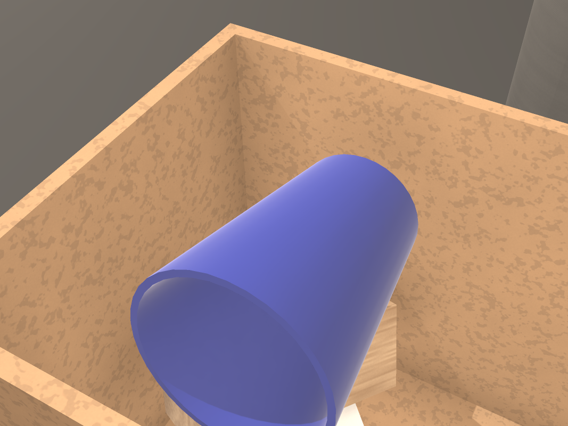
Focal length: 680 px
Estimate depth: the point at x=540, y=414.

About 40.2 cm.

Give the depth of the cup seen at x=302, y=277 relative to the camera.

About 22 cm.

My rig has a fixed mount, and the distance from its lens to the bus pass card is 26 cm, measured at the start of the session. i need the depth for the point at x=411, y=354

About 42.9 cm.

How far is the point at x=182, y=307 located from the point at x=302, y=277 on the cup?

About 6.7 cm.

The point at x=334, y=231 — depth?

About 24.4 cm.

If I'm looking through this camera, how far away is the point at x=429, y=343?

About 41.2 cm.

